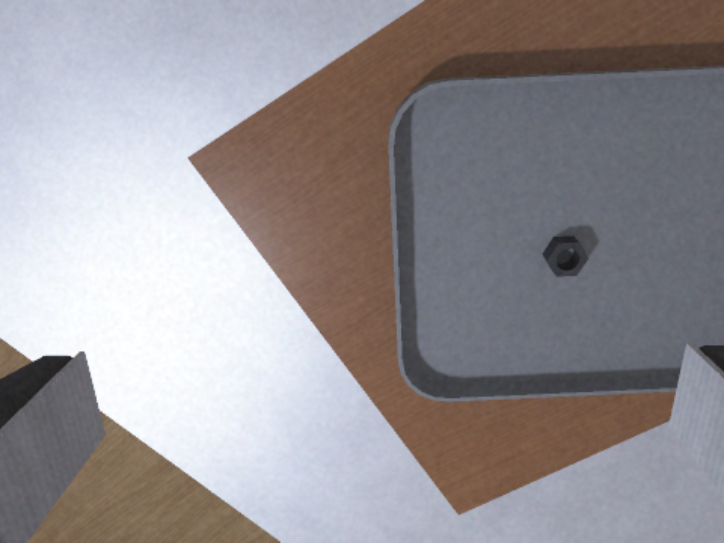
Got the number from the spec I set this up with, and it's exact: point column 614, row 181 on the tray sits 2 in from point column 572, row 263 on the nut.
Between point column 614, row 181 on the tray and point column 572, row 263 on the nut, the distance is 2 in.
